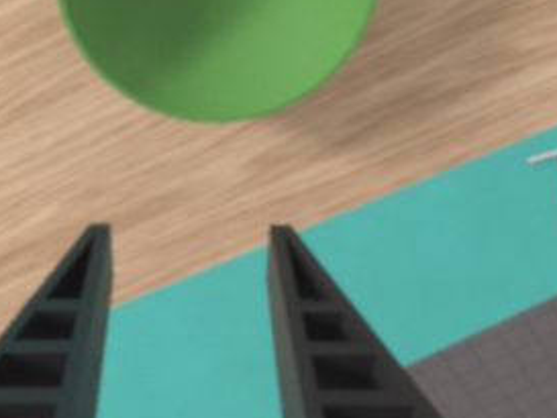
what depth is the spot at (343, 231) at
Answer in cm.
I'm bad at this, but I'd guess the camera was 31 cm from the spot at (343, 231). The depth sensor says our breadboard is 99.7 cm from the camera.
48.4 cm.
